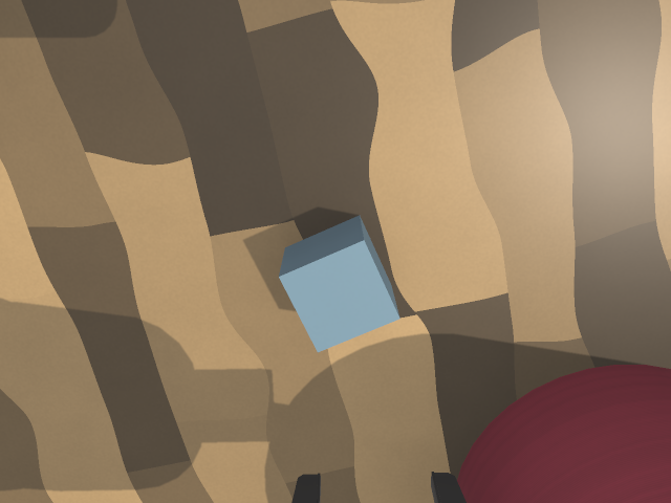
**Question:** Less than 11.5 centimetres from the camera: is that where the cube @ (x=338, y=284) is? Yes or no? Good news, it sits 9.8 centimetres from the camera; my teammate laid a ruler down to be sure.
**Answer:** yes

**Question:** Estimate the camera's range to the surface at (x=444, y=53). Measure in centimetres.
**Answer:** 10.1 centimetres

